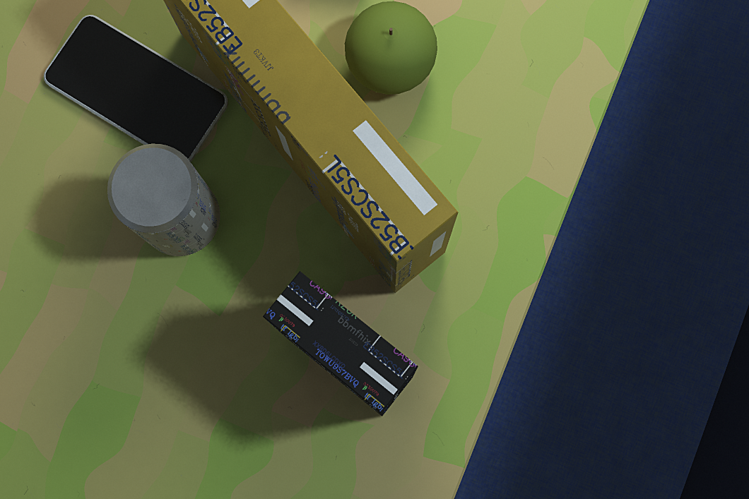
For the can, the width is 6.3 centimetres.
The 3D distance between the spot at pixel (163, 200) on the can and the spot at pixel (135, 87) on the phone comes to 17.2 centimetres.
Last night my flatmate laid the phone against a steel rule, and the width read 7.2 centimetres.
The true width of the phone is 7.2 centimetres.
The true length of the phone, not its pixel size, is 15 centimetres.
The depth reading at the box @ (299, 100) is 77.3 centimetres.
